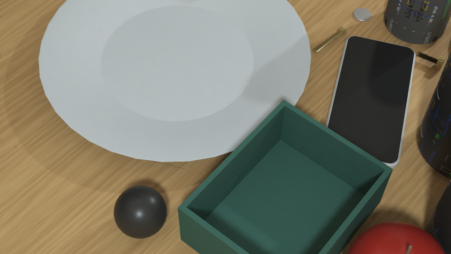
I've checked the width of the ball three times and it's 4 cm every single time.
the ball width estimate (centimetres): 4
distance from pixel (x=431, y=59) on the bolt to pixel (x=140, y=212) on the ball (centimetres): 32
